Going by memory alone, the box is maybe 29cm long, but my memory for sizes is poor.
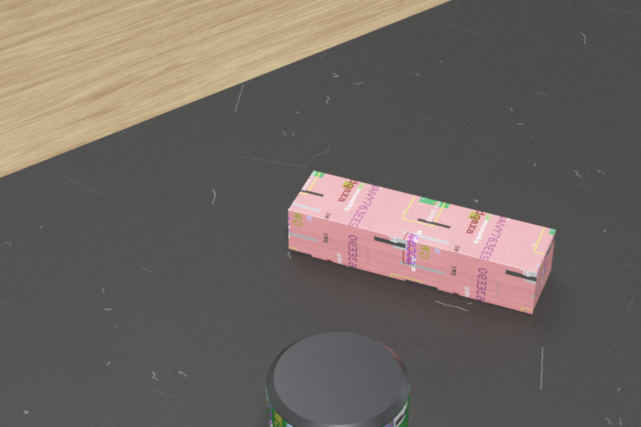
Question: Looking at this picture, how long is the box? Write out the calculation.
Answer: Distance ≈ 100.2 cm
Edges: (291, 205), (549, 273)
Apparent span = √((549 − 291)² + (273 − 205)²) = 267 px
Focal length ≈ 1550 px
Physical span = distance × apparent span / focal length = 100.2 × 267 / 1550 = 17.3 cm
